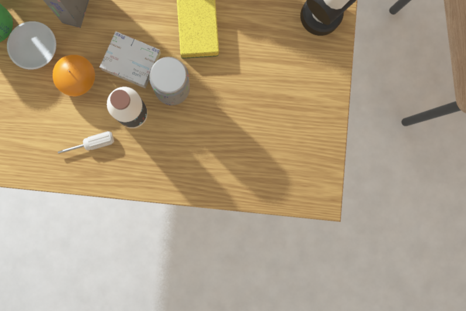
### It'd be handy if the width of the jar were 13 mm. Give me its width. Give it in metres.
I'd say 0.062 m.

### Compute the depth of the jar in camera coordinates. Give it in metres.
Approximately 0.96 m.

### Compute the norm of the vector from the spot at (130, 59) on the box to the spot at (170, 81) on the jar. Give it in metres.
0.141 m

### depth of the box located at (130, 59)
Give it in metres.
It's 1.069 m away.

